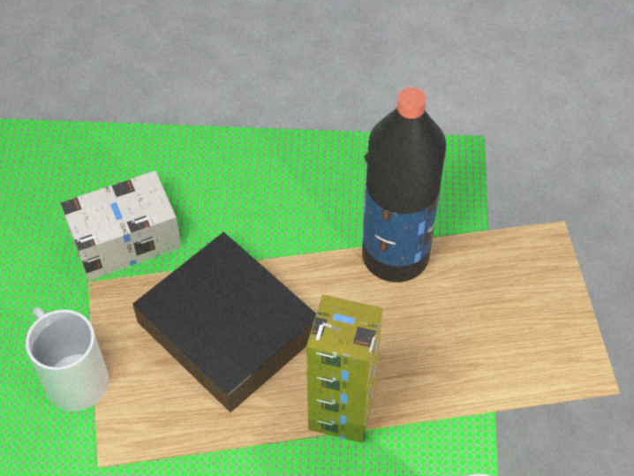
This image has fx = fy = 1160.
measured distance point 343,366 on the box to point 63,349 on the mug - 0.38 m
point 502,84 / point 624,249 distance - 0.49 m
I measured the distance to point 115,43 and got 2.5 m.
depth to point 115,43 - 2.5 m
